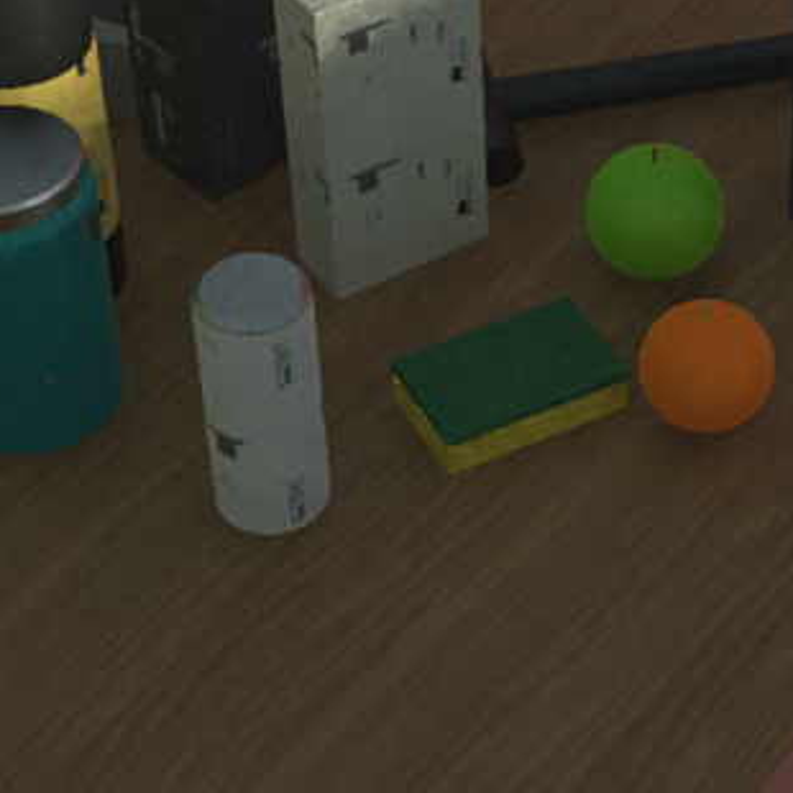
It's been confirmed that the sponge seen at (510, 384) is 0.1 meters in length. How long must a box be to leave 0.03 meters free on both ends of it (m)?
0.16 meters
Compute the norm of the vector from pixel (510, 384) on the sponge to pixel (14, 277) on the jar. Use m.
roughly 0.24 meters
